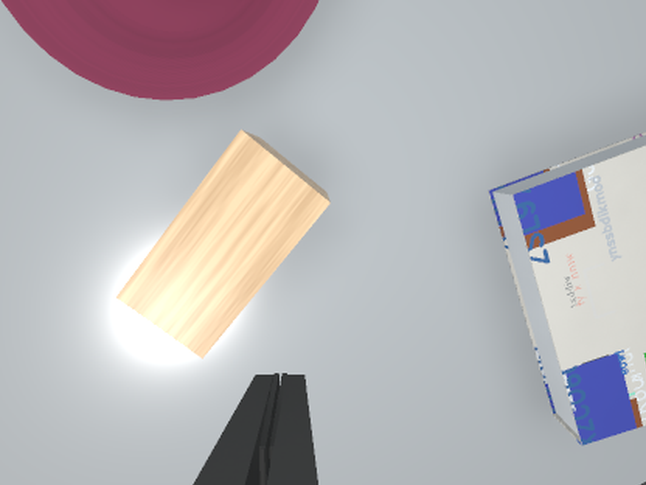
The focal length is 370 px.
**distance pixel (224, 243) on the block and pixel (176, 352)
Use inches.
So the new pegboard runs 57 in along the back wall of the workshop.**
4.6

